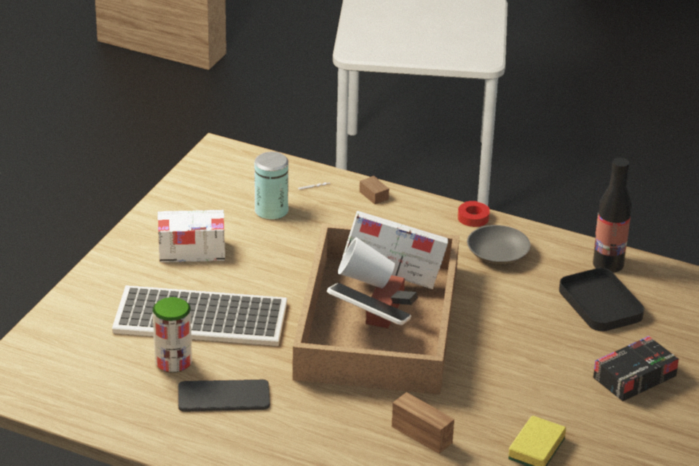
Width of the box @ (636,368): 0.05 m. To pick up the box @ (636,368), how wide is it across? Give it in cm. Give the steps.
Physical size = 5.0 cm (from the question)
So the width is 5.0 cm.
